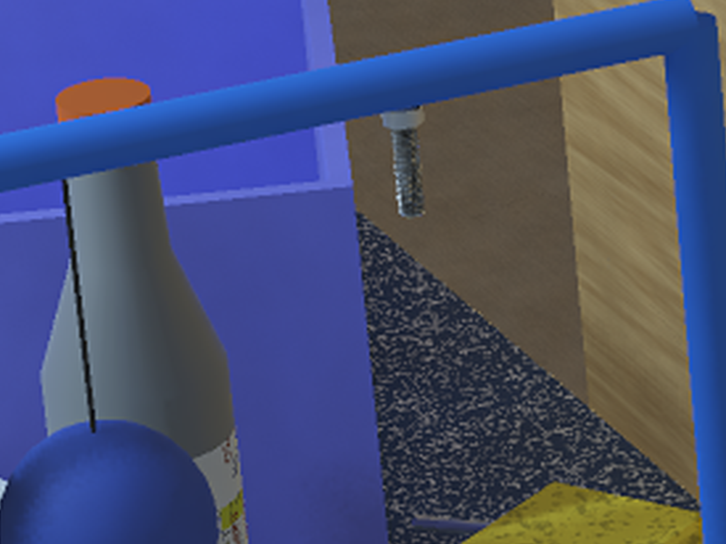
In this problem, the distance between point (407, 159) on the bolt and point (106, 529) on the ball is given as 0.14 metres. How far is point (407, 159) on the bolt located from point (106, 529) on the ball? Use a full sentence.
The 3D distance between point (407, 159) on the bolt and point (106, 529) on the ball comes to 0.14 metres.
